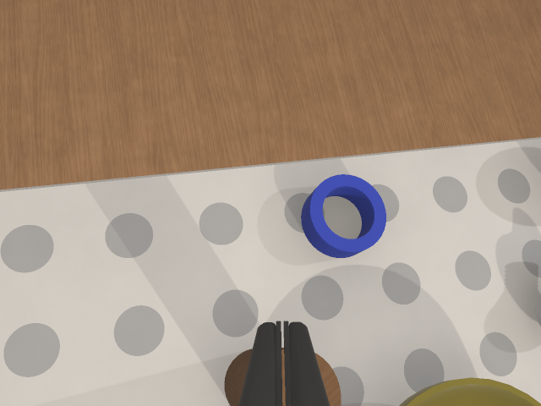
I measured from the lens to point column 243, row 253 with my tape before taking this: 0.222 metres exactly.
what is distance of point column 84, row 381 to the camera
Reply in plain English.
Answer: The depth of point column 84, row 381 is 0.192 metres.
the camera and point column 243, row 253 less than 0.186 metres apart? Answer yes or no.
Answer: no
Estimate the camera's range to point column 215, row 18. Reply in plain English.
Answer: Point column 215, row 18 is at a depth of 1.001 metres.
